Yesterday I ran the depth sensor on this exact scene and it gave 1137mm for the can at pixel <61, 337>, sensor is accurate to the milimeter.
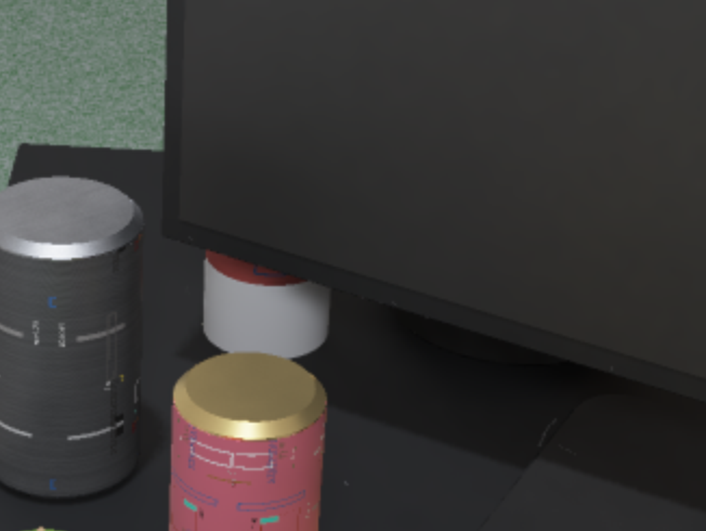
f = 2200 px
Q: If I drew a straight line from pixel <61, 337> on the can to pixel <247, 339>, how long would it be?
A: I get 208mm.
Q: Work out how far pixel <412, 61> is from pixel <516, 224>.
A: 101mm
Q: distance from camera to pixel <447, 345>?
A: 1344mm from the camera.
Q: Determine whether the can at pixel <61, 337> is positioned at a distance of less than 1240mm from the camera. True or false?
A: true
